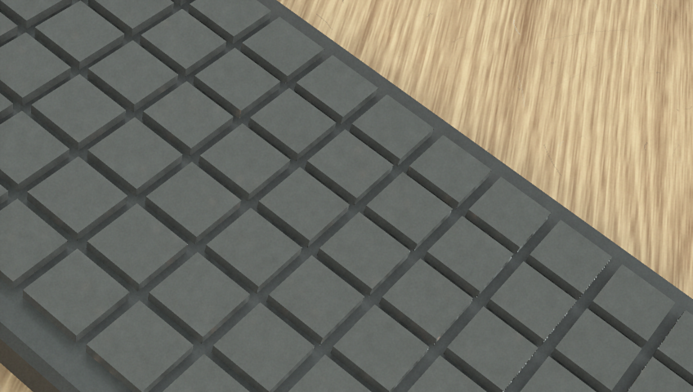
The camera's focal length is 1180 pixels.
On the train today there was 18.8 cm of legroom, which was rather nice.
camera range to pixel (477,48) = 36.2 cm
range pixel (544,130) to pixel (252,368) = 13.4 cm
